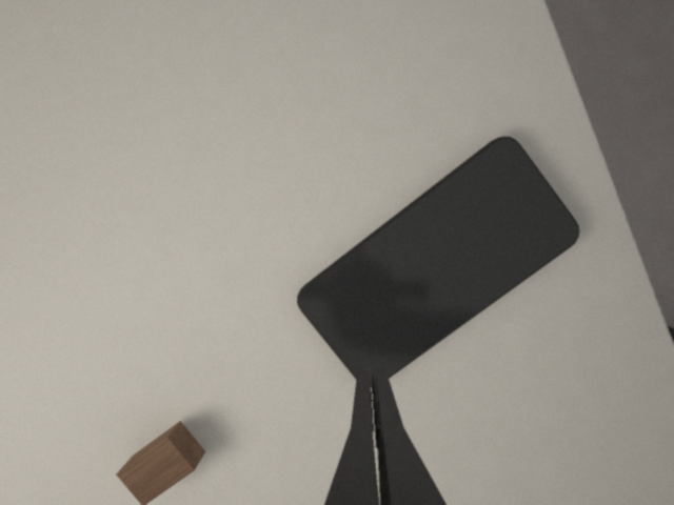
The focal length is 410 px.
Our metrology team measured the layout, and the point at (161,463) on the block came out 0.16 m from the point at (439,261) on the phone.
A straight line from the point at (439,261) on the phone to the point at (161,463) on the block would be 0.16 m long.
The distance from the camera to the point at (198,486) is 0.212 m.
